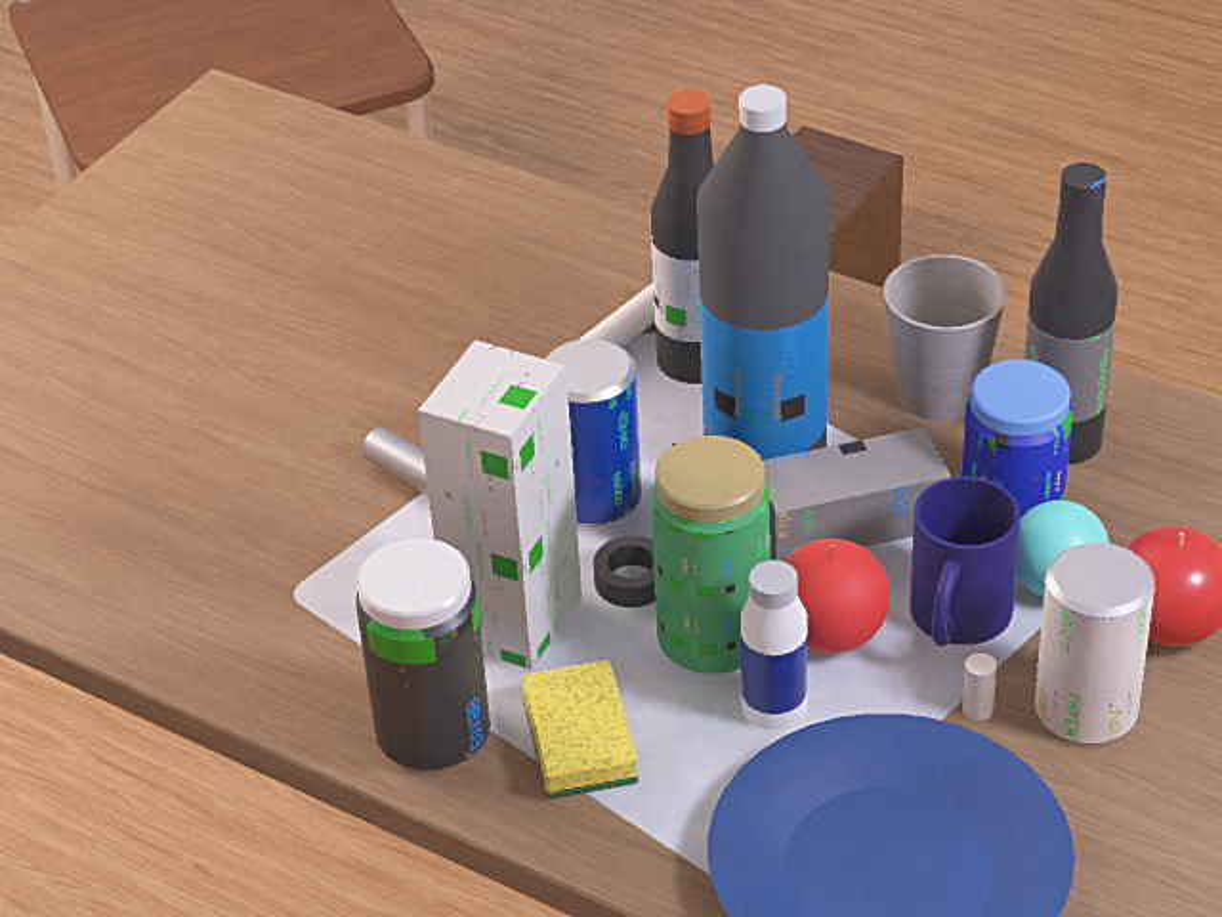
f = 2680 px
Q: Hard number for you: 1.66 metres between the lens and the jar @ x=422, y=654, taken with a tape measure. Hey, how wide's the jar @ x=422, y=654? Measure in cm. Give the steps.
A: Depth ≈ 166.0 cm (your figure)
Endpoints: (365, 660), (481, 648)
Span in pixels = √((481 − 365)² + (660 − 648)²) = 117 px
Physical span = depth × span in pixels ÷ focal length = 166.0 × 117 ÷ 2680 = 7.2 cm
